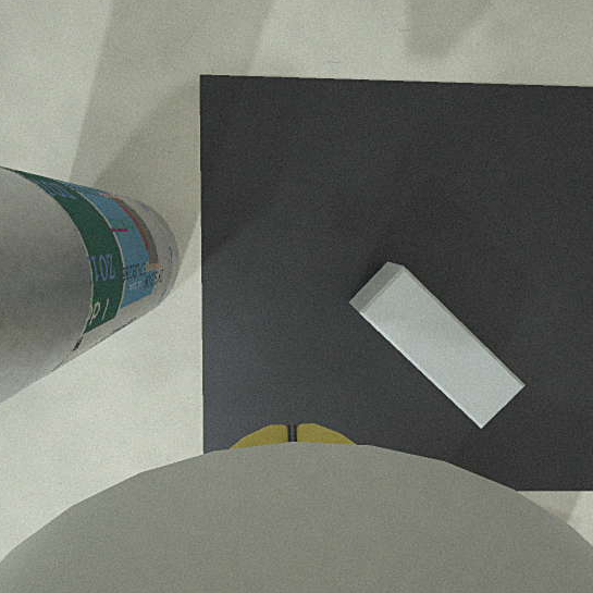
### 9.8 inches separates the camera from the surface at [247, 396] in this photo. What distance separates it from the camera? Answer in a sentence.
It's 9.8 inches away.

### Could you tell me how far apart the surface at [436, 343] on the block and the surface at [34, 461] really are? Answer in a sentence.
I get 8.5 inches.

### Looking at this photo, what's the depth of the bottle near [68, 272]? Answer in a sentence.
The depth is 4.5 inches.

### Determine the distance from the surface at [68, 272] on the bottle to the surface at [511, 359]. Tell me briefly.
8.7 inches

